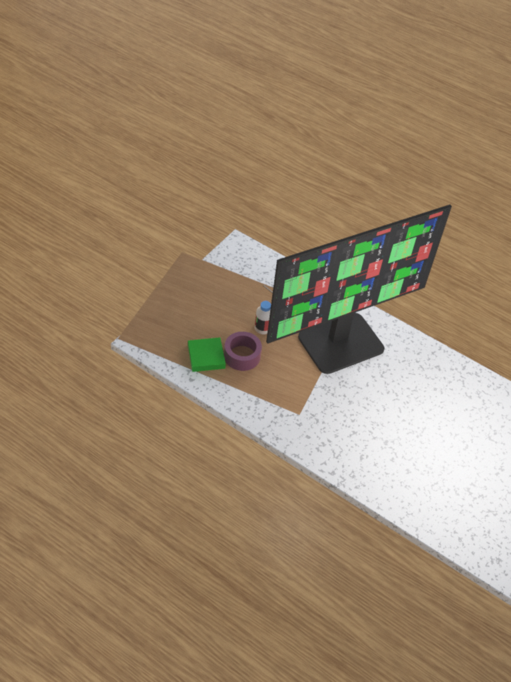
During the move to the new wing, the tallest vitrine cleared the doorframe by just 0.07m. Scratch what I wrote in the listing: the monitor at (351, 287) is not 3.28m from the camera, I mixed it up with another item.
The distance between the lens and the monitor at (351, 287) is 2.37m.
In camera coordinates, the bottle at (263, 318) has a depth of 2.52m.
